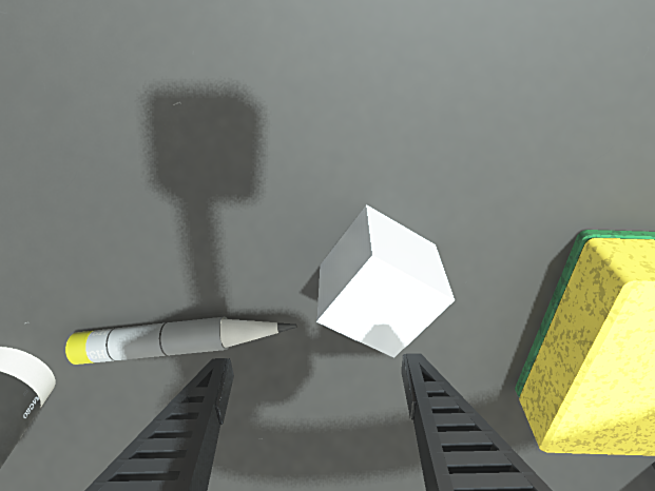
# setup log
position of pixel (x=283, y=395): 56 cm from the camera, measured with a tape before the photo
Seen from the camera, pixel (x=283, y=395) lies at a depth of 56 cm.
